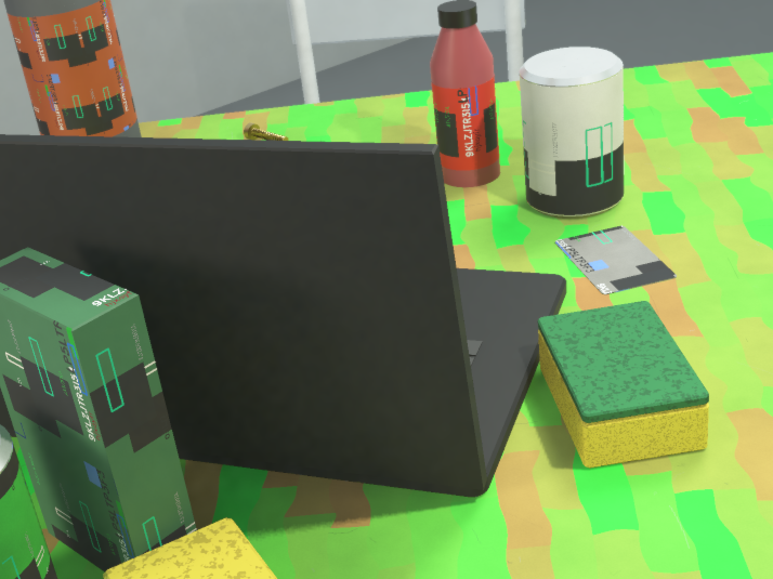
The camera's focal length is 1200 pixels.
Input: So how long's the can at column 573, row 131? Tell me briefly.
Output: Roughly 12.5 cm.
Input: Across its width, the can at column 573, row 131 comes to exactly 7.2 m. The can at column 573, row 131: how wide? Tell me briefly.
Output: That 7.2 m doesn't fit this picture. I'd estimate 7.2 cm.
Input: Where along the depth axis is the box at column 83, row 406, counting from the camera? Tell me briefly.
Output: Close to 54.3 cm.
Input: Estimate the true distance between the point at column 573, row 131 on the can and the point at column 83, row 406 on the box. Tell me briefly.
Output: I get 45.7 cm.
